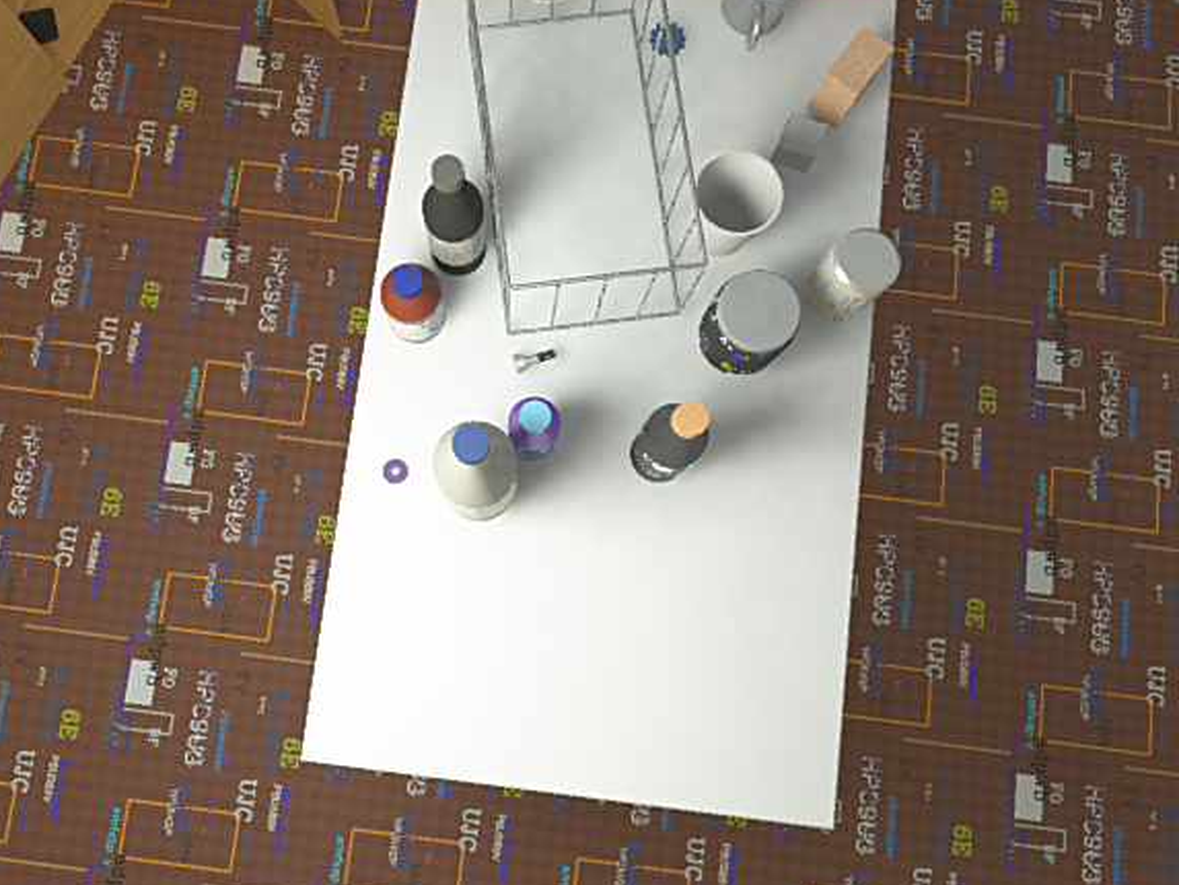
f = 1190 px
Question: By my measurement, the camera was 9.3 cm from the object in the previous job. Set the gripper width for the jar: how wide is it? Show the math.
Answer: Distance from the camera ≈ 115.3 cm
Opposite edges: (719, 292), (780, 353)
Size in the image = √((780 - 719)² + (353 - 292)²) = 86 px
Actual size = distance from the camera × size in the image / focal length = 115.3 × 86 / 1190 = 8.3 cm
